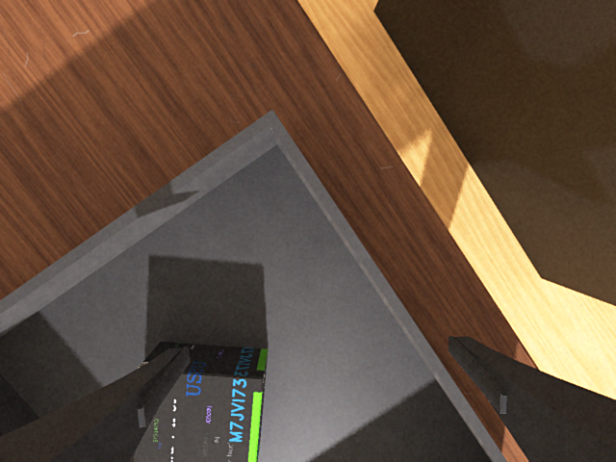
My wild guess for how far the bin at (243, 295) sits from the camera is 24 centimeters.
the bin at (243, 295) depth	19.1 centimeters.
